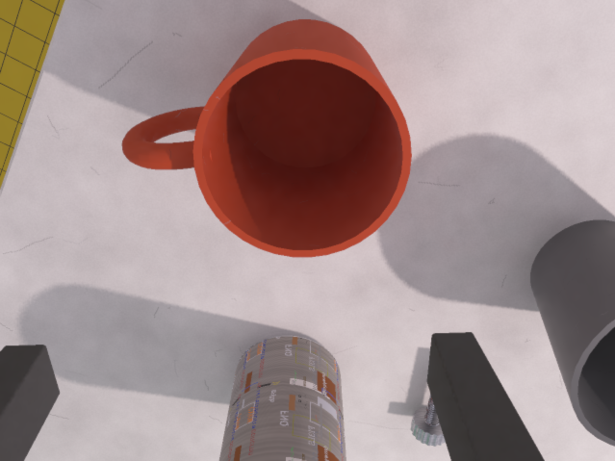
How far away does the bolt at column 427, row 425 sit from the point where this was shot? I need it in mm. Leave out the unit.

345

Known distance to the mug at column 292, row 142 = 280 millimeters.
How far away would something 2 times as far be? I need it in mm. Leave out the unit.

560

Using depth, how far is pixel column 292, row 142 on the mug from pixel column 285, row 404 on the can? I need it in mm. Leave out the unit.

134

